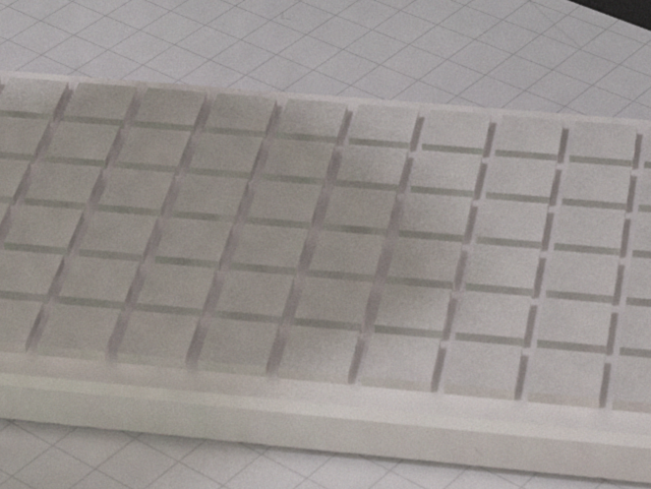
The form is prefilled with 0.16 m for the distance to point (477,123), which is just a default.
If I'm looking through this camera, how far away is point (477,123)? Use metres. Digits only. 0.654
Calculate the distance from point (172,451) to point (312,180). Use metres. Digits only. 0.092
